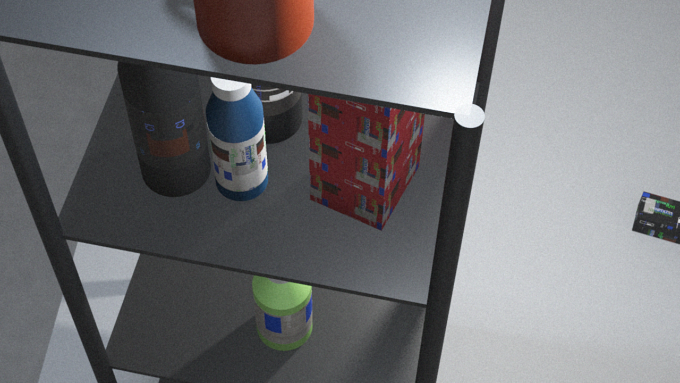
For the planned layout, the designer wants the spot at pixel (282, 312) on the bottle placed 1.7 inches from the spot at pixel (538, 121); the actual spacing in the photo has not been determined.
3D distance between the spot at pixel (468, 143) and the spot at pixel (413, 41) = 3.1 inches
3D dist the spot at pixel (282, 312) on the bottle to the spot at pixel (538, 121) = 27.1 inches
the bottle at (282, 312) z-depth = 43.7 inches
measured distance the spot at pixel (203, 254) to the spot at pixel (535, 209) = 29 inches
